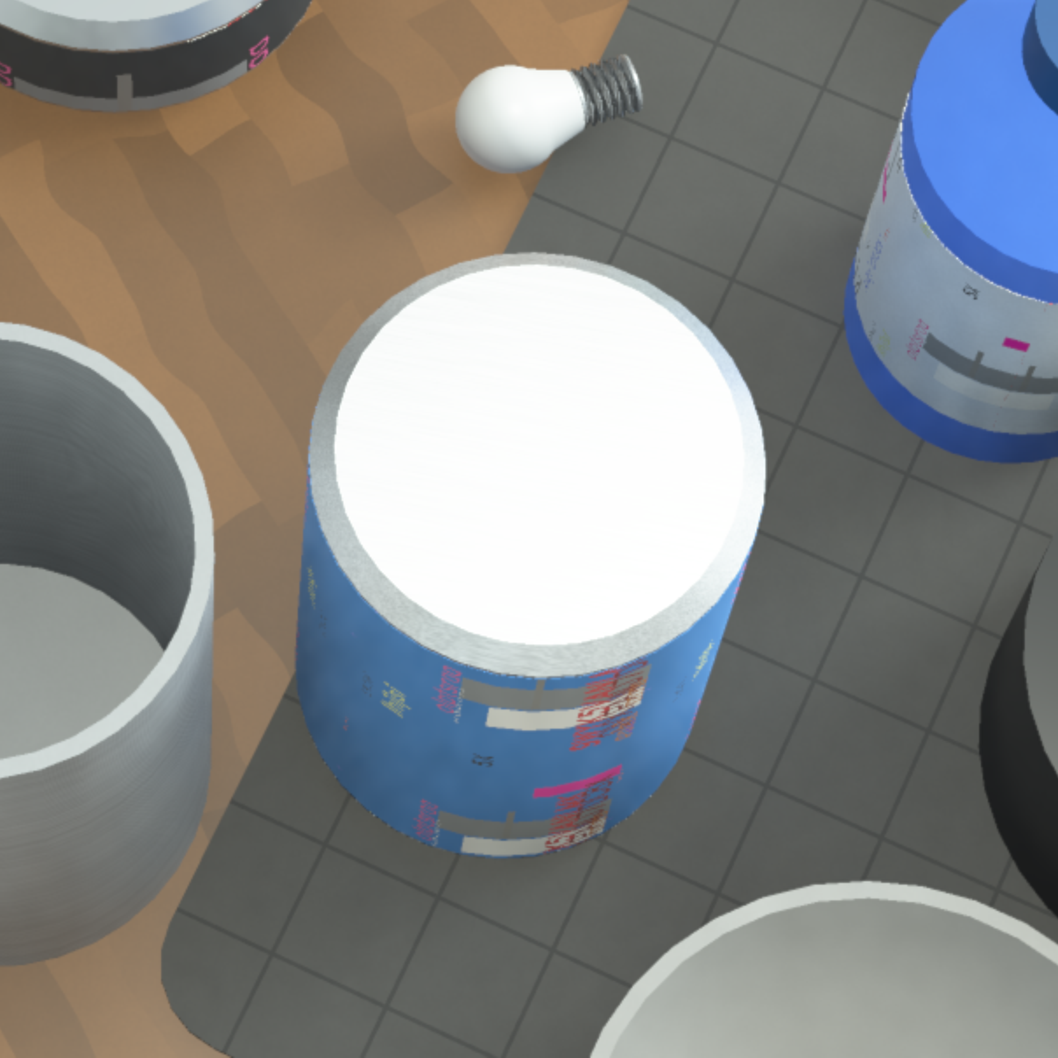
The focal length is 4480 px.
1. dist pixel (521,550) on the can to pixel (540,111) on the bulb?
They're about 15.3 cm apart.
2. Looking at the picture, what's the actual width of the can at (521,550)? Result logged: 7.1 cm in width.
7.1 cm
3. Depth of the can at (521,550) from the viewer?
71.6 cm.
